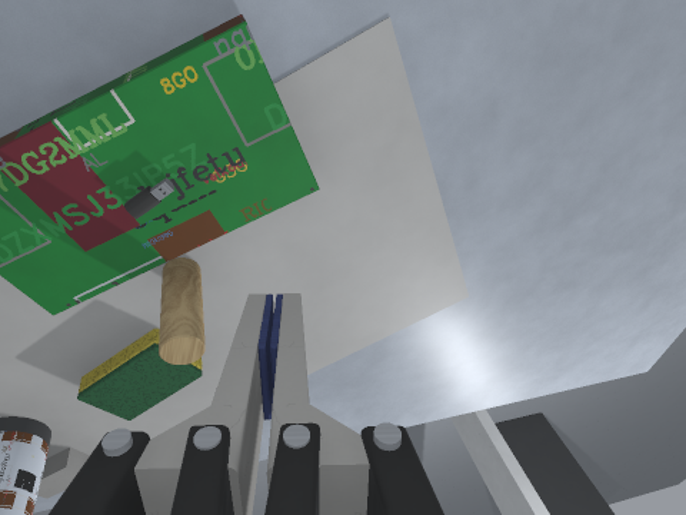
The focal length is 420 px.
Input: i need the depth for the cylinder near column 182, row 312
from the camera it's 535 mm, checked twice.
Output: 535 mm.
